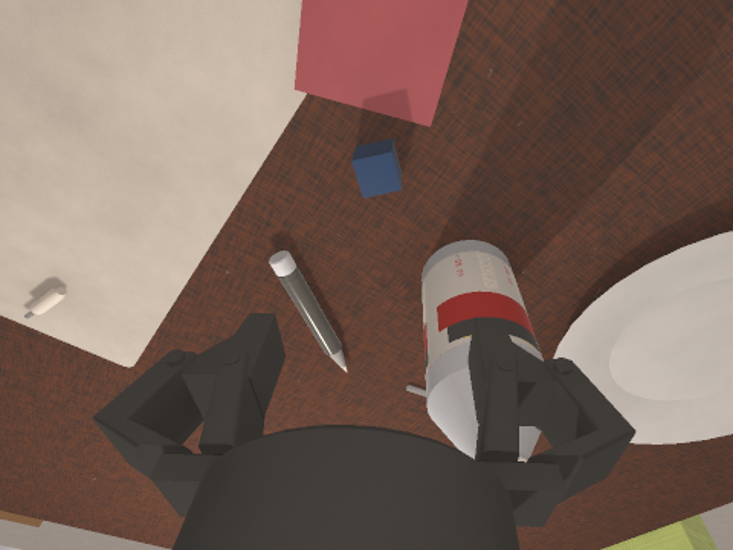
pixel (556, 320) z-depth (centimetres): 32.3
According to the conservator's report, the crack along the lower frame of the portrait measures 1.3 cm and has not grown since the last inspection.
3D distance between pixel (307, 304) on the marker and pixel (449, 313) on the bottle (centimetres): 12.6
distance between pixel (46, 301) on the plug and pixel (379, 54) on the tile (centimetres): 32.4
